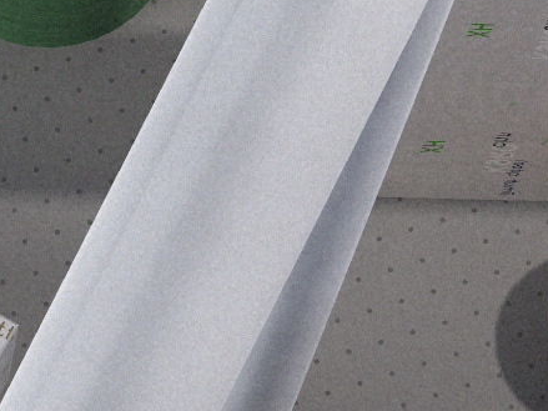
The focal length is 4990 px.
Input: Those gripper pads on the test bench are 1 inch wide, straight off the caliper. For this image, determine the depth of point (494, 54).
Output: 61.6 inches.
